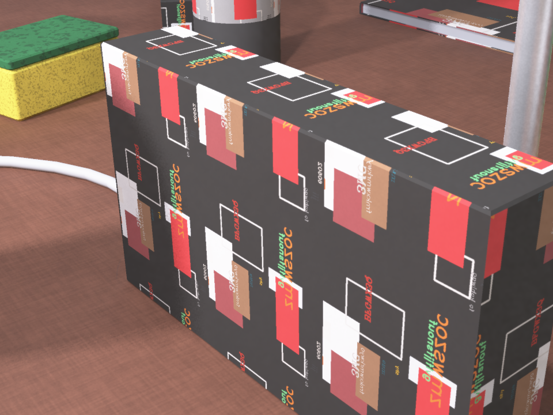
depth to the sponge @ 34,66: 52.5 cm
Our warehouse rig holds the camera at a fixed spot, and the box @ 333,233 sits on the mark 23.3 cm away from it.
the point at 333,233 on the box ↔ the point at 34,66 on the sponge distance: 32.4 cm
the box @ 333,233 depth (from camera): 23.3 cm
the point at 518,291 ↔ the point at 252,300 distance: 9.7 cm
